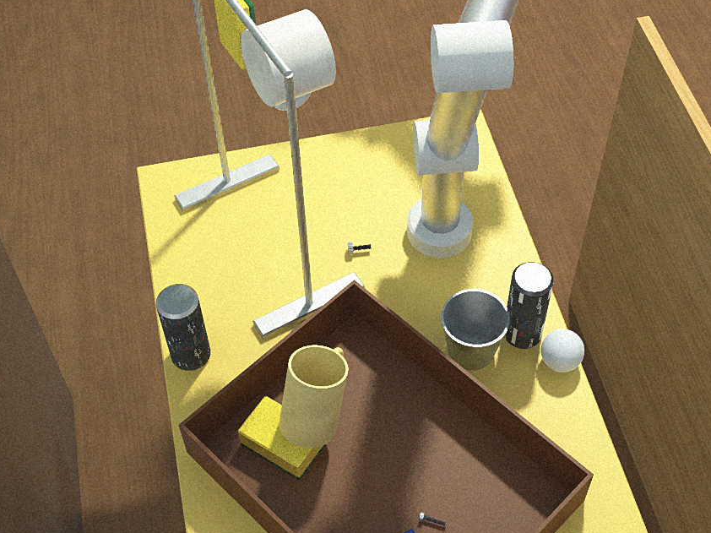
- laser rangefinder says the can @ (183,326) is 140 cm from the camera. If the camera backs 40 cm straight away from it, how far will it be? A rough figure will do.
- 180 cm.
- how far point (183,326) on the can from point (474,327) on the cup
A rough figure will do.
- About 39 cm.
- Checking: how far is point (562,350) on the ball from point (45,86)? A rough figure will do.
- About 171 cm.
